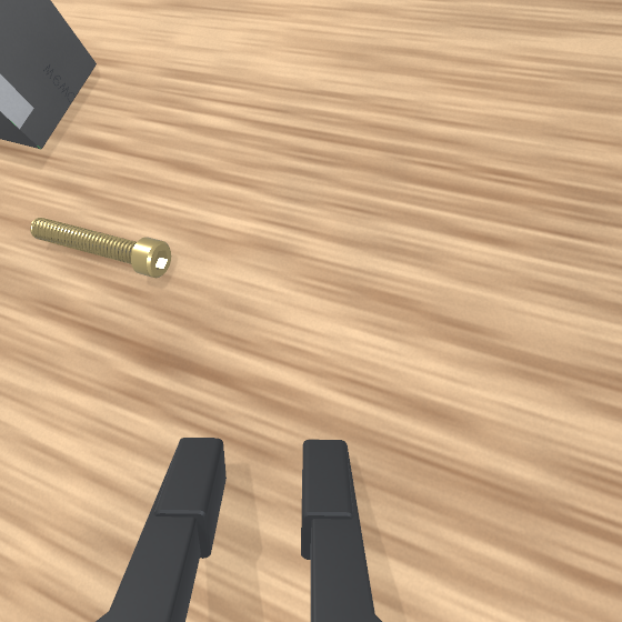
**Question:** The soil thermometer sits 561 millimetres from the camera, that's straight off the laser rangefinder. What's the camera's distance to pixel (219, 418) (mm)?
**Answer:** 137

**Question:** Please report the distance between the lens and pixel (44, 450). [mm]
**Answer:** 143

